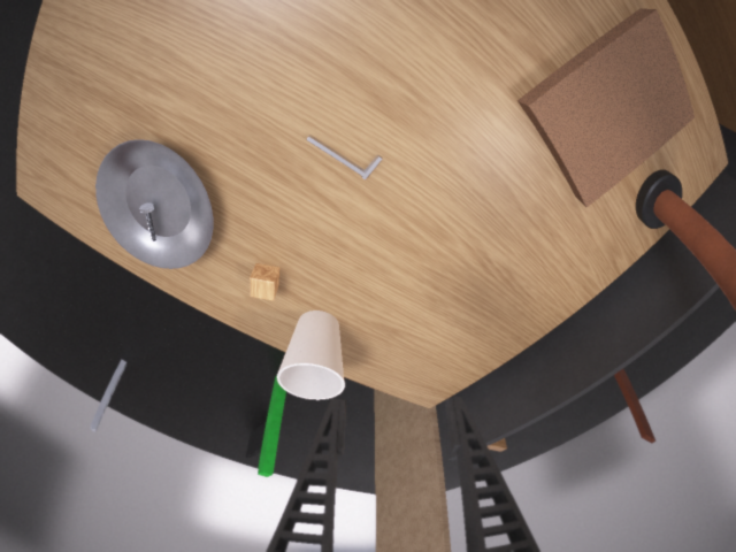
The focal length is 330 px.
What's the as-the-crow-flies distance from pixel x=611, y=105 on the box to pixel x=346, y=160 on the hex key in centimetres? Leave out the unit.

29.8

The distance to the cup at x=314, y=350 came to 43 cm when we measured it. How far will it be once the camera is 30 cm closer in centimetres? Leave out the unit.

13

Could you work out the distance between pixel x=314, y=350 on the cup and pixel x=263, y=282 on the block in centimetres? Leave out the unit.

11.3

